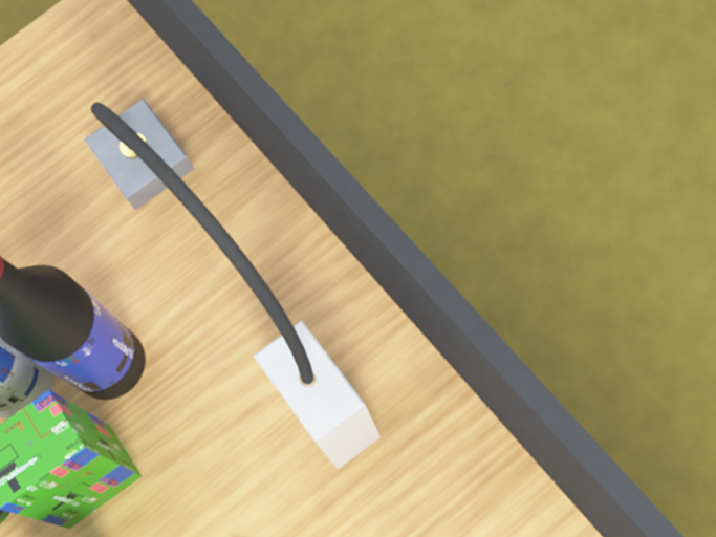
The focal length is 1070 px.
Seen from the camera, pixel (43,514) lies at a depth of 93.4 centimetres.
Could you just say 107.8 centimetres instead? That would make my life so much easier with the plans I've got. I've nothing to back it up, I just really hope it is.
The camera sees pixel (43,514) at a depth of 93.4 centimetres.
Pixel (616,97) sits 198.2 centimetres from the camera.
